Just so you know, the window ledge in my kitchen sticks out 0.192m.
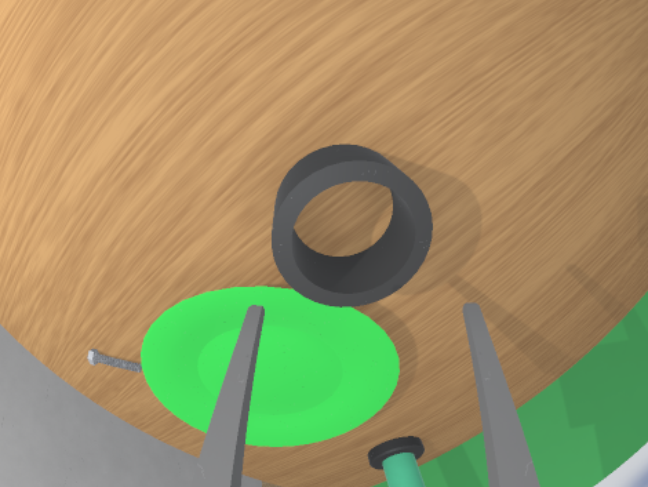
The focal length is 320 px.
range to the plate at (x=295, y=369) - 0.301m.
